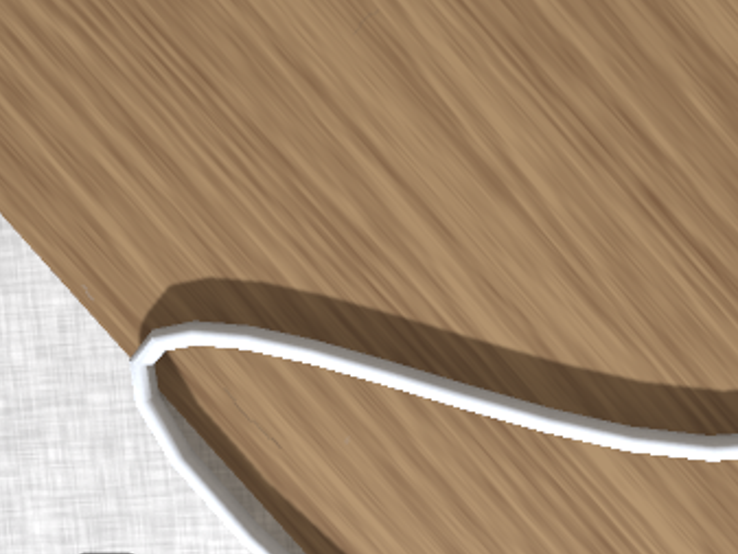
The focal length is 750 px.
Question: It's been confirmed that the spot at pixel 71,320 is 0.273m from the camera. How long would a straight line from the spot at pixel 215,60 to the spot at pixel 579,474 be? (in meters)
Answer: about 0.19m

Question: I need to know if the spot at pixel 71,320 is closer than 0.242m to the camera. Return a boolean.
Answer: false

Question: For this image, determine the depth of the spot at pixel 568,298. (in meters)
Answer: about 0.252m

